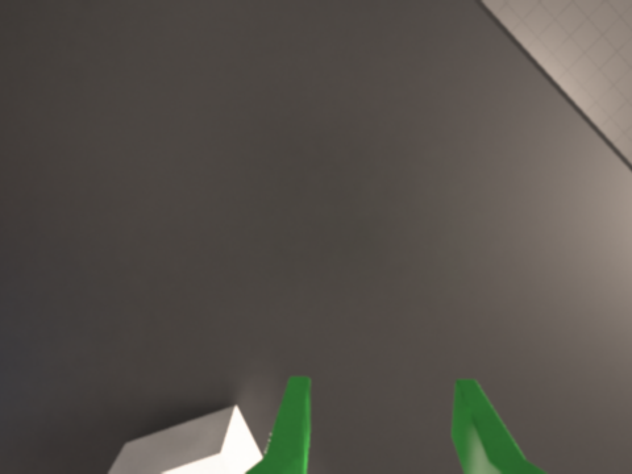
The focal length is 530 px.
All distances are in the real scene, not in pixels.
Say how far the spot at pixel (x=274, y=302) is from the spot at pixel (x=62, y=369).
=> 0.072 m
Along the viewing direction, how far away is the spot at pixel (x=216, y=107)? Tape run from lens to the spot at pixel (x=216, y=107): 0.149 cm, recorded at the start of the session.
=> I think there's been a mix-up: it looks like 0.149 m, not 0.149 cm.
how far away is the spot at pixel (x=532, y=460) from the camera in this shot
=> 0.177 m
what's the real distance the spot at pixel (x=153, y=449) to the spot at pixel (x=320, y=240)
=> 0.085 m
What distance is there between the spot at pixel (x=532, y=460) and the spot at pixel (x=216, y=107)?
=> 0.153 m
